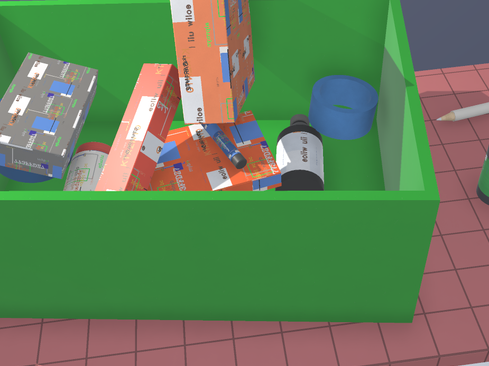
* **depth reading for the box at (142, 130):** 29 inches
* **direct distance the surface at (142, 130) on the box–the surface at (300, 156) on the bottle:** 10 inches
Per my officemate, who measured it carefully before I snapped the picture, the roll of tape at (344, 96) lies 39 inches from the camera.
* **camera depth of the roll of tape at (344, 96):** 39 inches
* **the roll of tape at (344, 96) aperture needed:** 4 inches
